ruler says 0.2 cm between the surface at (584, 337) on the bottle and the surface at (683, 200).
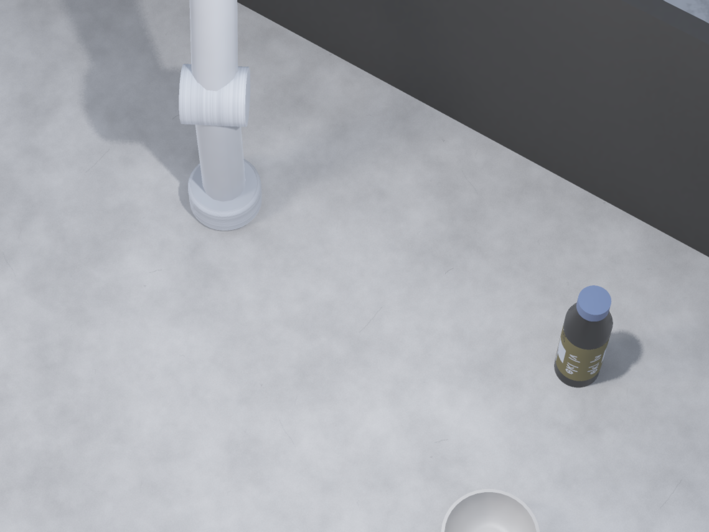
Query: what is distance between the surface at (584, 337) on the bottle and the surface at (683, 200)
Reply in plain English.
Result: It looks closer to 0.2 m, so I'd double-check that 0.2 cm.
